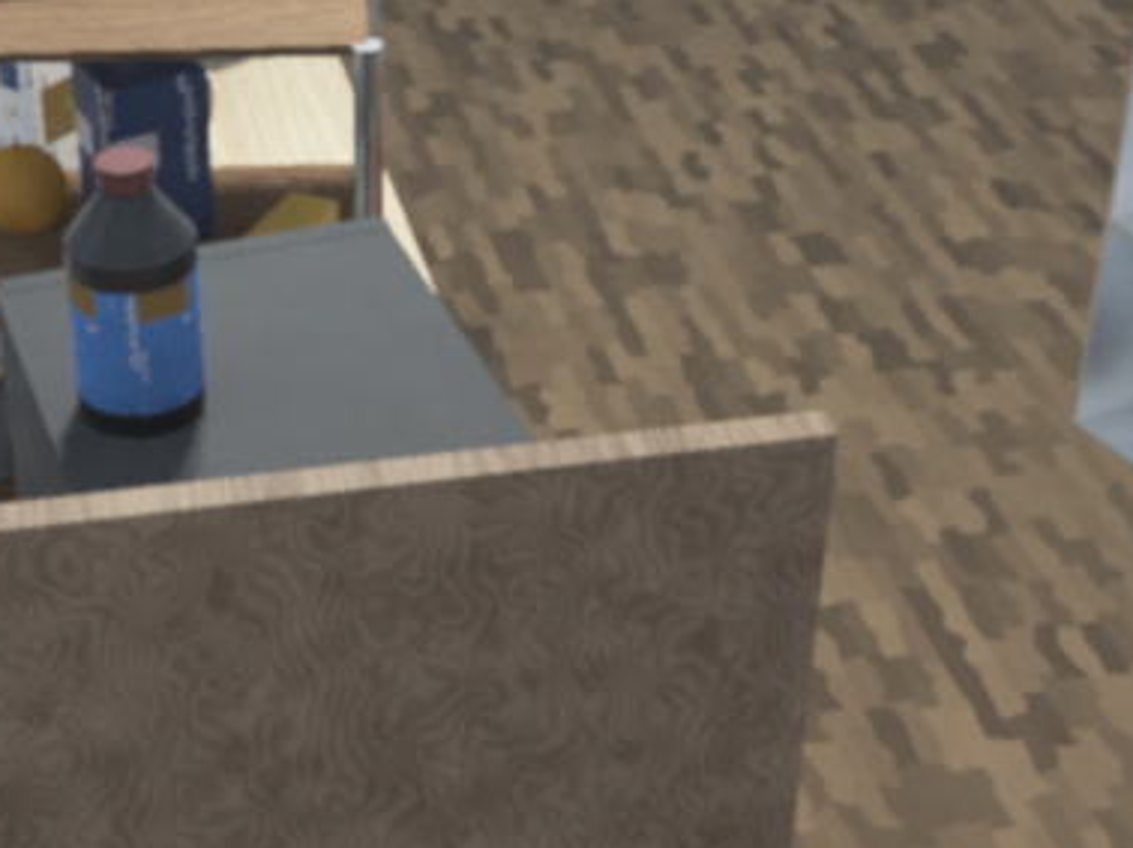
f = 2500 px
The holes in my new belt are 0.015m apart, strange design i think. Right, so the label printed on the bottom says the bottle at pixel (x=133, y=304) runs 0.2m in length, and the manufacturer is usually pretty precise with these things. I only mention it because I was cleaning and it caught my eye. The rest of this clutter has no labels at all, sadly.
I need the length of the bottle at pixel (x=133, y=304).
0.2m
